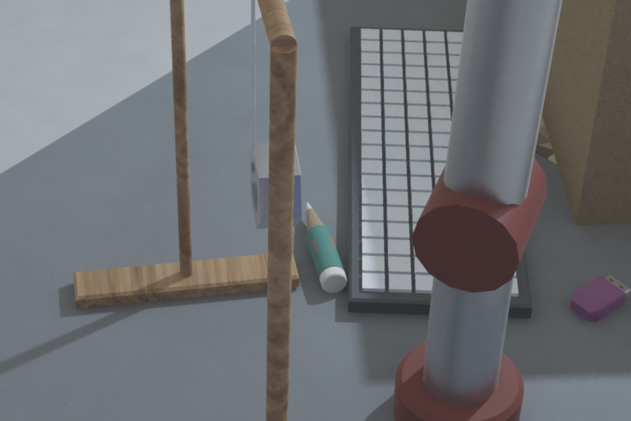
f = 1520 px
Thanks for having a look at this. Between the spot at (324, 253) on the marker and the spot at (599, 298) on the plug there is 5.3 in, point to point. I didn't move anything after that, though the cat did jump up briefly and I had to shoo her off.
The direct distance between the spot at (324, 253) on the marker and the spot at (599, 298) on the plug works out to 5.3 in.
